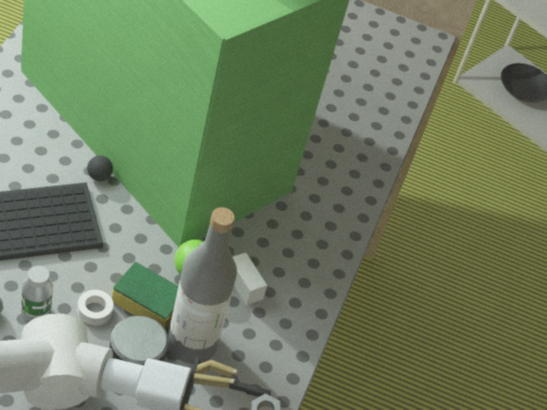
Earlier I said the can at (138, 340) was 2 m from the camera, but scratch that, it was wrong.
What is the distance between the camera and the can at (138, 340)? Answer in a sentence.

It's 1.78 m away.

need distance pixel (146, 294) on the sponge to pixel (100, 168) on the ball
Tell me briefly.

Estimated: 0.26 m.

